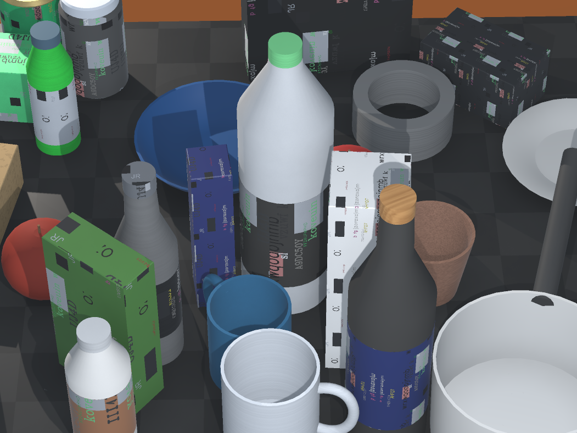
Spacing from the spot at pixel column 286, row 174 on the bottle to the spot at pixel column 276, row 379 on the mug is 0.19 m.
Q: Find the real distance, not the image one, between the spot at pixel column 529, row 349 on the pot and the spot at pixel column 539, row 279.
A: around 0.08 m
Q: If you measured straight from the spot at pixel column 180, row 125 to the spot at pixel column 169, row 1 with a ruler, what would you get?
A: around 0.43 m
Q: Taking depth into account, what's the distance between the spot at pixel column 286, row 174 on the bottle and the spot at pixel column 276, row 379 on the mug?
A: 0.19 m
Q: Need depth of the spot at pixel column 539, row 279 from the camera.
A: around 1.72 m
